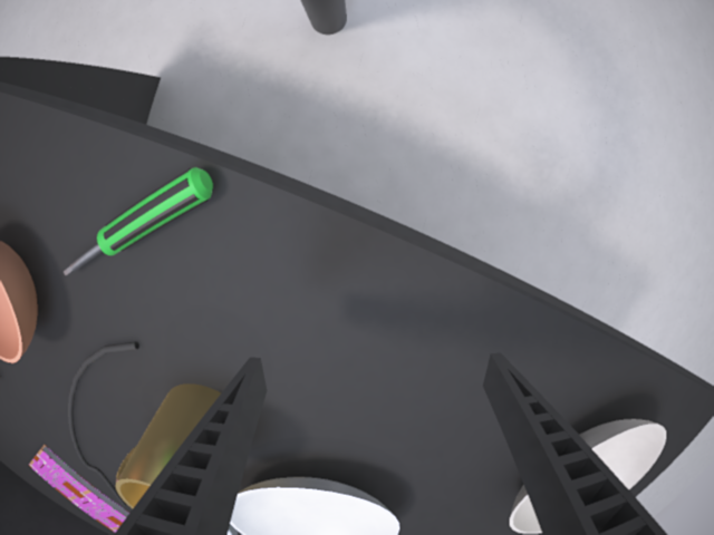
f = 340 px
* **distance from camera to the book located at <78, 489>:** 29.3cm
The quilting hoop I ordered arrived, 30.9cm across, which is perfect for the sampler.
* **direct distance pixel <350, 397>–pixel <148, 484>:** 13.4cm
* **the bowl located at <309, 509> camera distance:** 26.4cm
